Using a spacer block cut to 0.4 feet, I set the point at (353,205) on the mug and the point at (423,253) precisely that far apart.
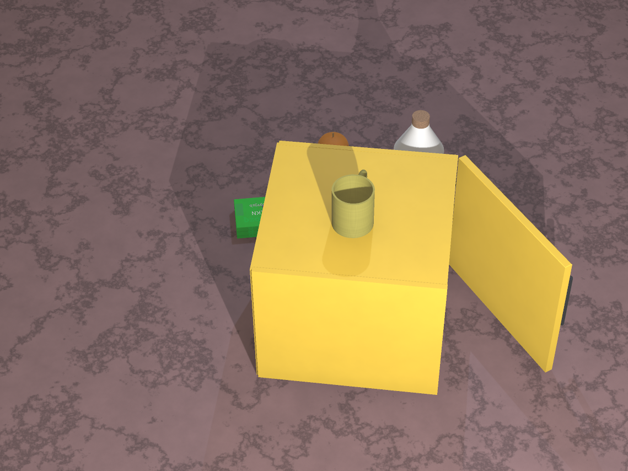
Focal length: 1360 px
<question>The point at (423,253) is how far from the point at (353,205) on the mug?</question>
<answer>I get 0.4 feet.</answer>
